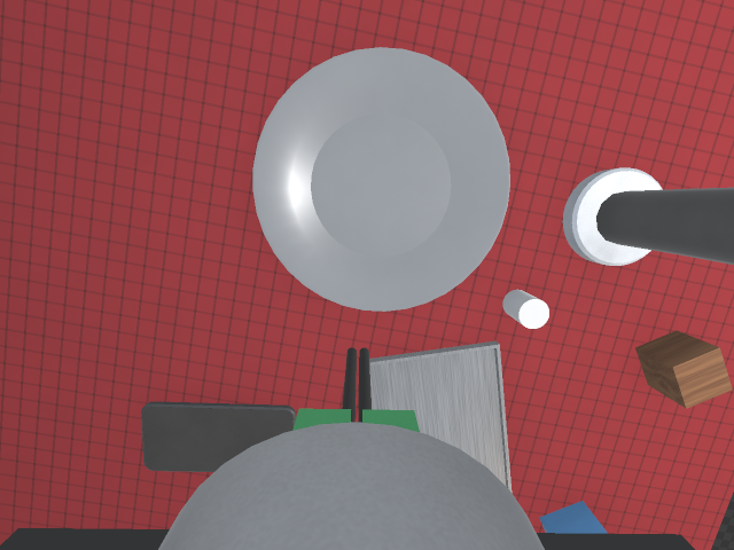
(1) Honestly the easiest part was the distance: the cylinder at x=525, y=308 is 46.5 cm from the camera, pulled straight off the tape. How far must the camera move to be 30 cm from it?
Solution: 16.5 cm.
